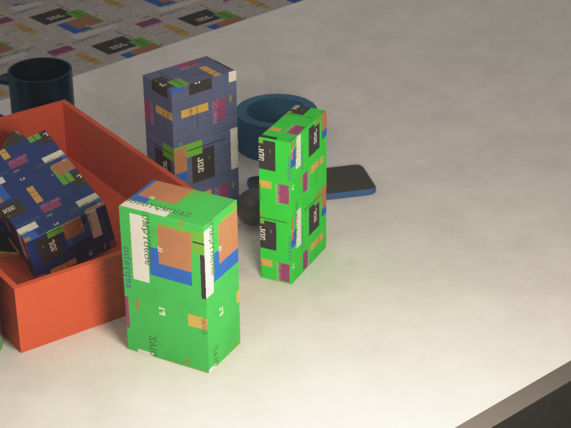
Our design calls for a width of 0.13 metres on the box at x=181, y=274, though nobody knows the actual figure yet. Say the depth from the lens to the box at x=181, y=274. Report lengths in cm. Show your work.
Physical span ≈ 11.3 cm
Edges: (123, 278), (238, 275)
Apparent span = √((238 - 123)² + (278 - 275)²) = 115 px
Focal length ≈ 1580 px
Distance = focal length × physical span / apparent span = 1580 × 11.3 / 115 = 155.3 cm
